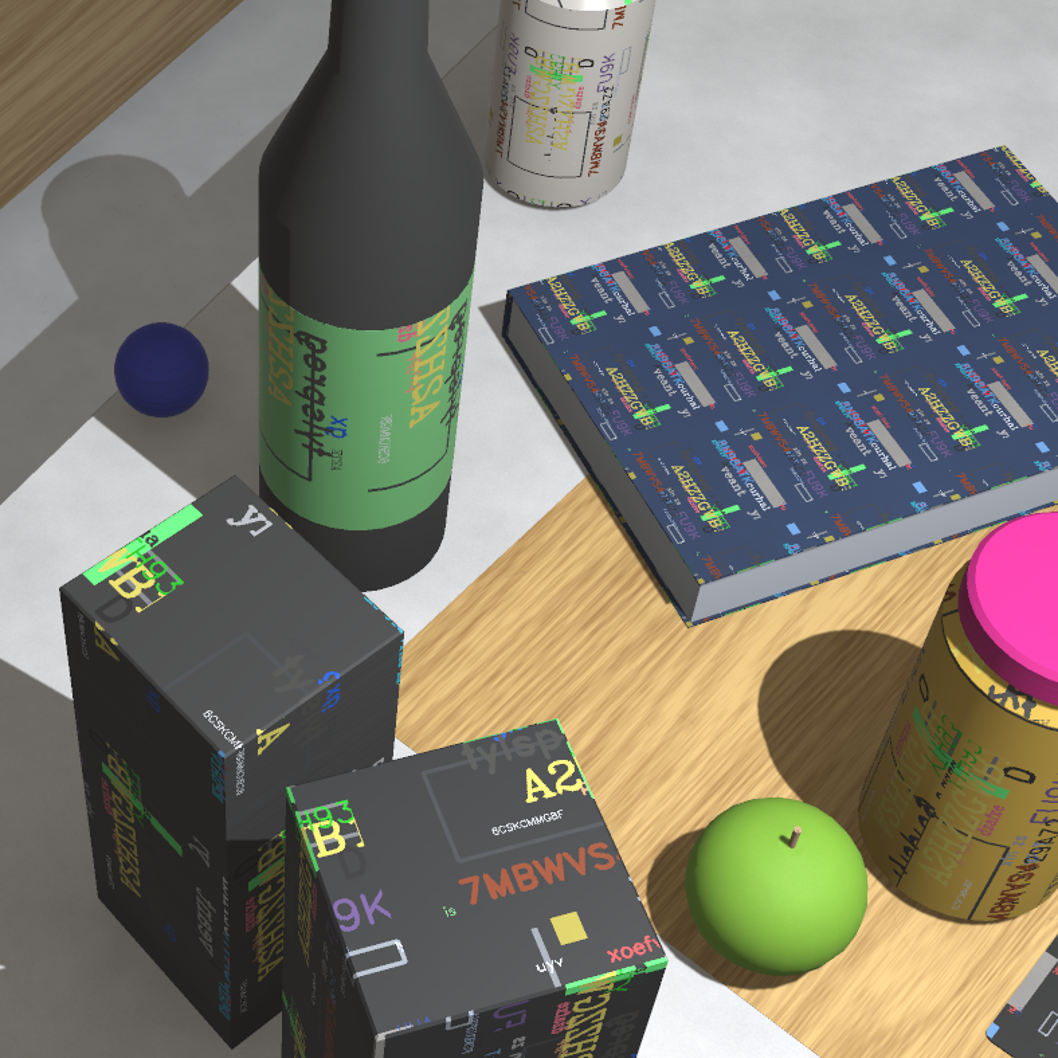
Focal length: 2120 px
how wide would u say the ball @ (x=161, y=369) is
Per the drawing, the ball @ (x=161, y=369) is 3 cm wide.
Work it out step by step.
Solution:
Actual size ~ 3.0 cm (given)
No estimate is needed, so the answer is 3.0 cm.
